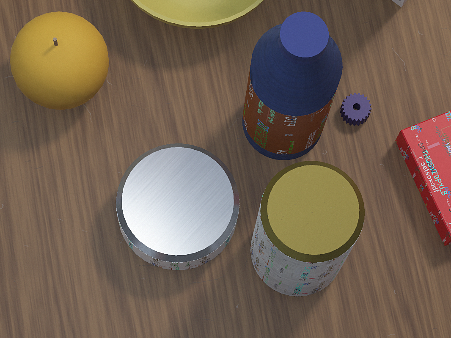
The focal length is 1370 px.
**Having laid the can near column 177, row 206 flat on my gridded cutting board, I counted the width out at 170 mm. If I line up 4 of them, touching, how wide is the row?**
680 mm

